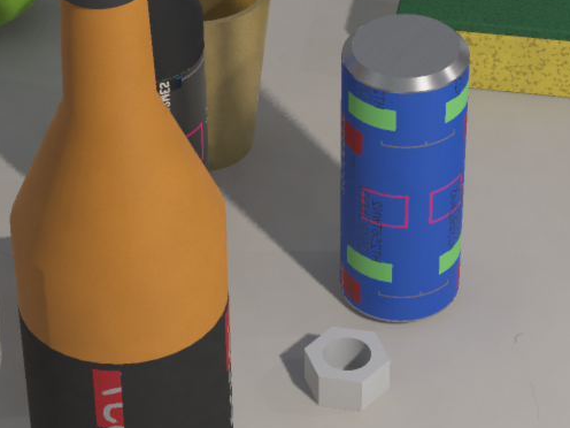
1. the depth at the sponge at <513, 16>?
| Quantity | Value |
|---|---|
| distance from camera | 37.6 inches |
37.6 inches.
